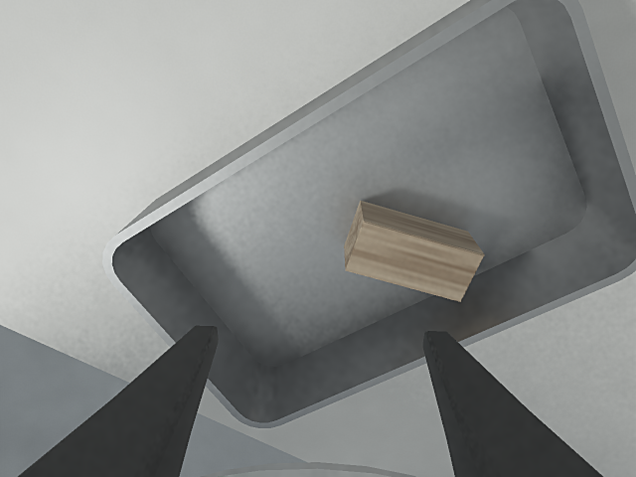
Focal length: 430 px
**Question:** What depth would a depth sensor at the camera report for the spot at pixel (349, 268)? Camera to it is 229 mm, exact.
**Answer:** 229 mm

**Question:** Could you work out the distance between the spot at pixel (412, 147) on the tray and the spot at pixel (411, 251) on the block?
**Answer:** 57 mm

